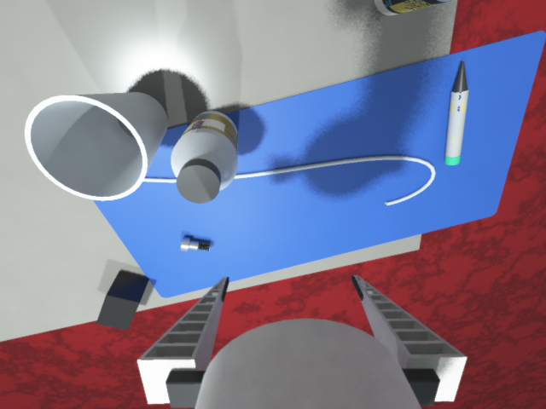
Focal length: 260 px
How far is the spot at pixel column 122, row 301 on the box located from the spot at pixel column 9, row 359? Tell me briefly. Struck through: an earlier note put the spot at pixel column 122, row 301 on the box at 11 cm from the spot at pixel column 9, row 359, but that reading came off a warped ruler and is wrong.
That's roughly 187.5 cm.
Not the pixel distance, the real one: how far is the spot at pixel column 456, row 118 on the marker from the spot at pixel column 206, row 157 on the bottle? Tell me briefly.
About 29.2 cm, straight-line.
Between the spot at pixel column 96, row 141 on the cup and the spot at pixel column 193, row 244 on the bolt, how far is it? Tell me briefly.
roughly 16.9 cm
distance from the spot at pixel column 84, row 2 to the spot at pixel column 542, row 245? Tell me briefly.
Around 218.6 cm, point to point.
